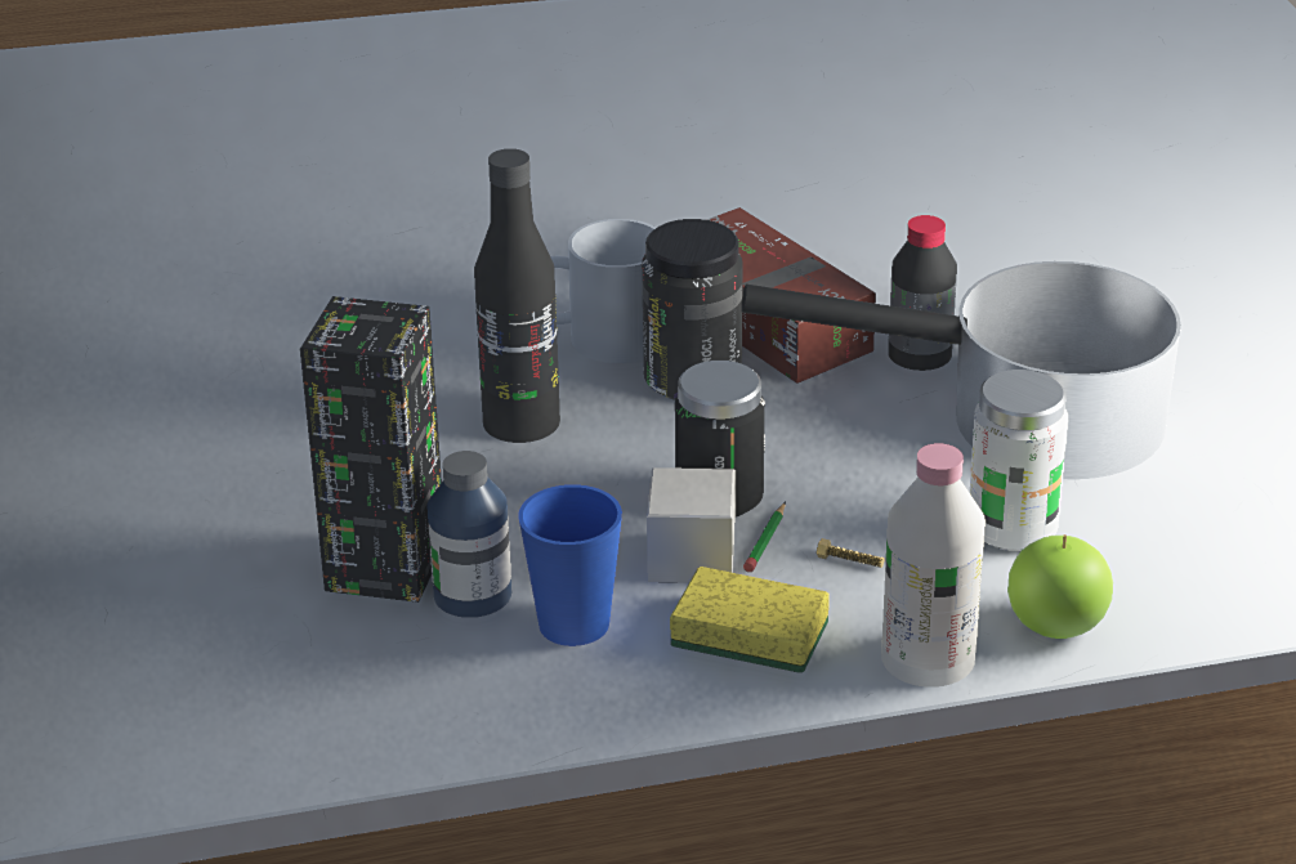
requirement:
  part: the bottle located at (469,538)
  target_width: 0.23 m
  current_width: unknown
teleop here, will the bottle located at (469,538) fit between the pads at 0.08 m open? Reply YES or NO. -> YES
